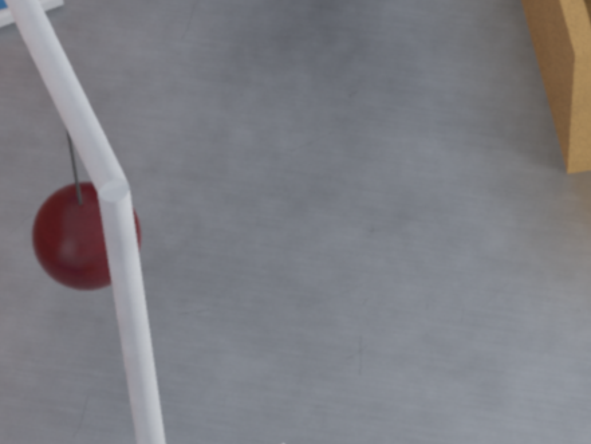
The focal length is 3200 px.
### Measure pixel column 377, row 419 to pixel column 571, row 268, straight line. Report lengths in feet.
approx. 0.5 feet

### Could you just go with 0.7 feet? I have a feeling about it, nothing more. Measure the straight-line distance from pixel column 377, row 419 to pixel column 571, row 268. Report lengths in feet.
approx. 0.5 feet

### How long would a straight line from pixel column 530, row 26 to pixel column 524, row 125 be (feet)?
approx. 0.2 feet

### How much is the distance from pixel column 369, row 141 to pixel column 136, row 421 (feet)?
approx. 1 foot

